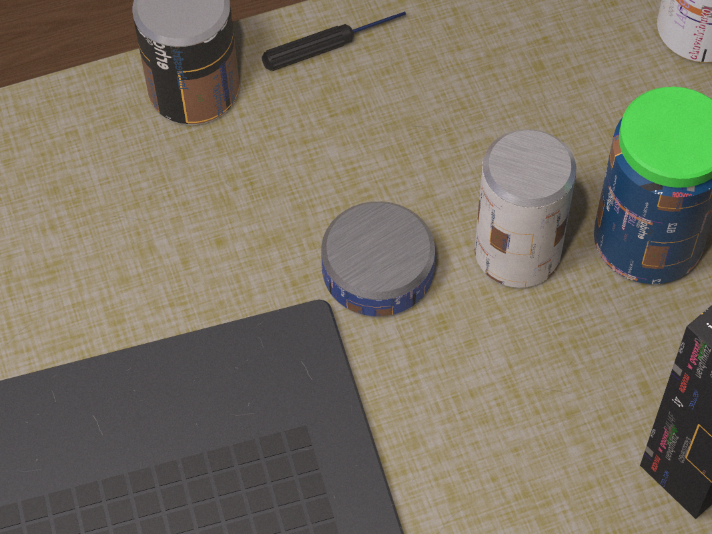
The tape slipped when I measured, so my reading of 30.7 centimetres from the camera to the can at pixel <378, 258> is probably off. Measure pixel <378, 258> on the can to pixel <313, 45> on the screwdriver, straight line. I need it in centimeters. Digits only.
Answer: 22
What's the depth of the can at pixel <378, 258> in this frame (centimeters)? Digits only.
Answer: 125.2
